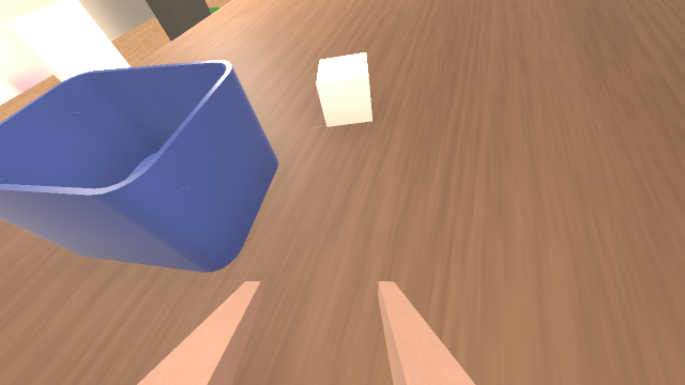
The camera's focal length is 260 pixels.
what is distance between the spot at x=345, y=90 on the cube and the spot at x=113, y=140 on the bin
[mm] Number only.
203
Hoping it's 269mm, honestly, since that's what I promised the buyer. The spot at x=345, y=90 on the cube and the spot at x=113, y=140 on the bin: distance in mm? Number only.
203
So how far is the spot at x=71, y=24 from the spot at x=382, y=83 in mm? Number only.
2402
